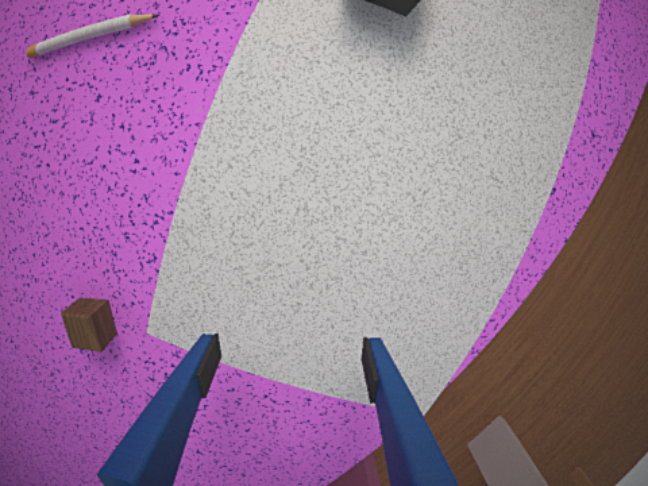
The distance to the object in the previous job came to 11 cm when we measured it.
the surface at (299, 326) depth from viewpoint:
21 cm
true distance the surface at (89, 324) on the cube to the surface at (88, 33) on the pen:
18.6 cm
